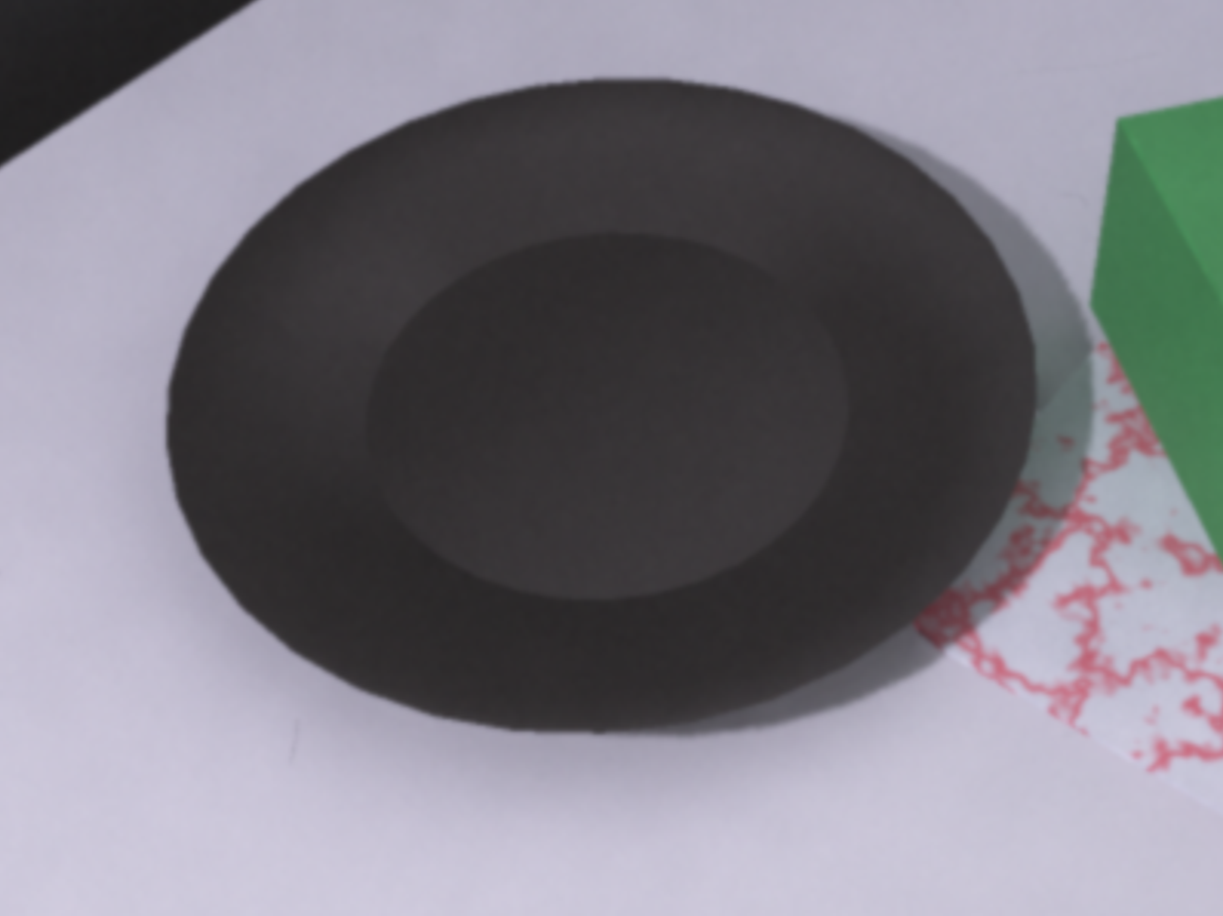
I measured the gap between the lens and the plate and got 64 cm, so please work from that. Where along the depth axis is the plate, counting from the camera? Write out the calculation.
Depth ≈ 64.0 cm (your figure)
There's nothing to calculate: the depth is 64.0 cm.
